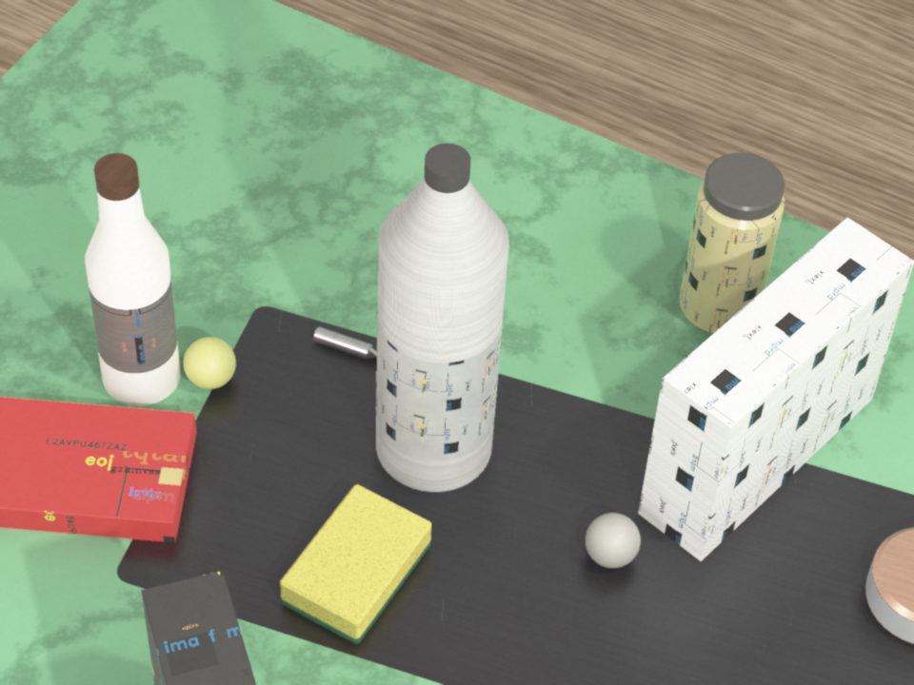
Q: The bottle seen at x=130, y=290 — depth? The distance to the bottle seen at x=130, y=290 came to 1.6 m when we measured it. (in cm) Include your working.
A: Depth ≈ 160.0 cm (from the question)
So the depth is 160.0 cm.
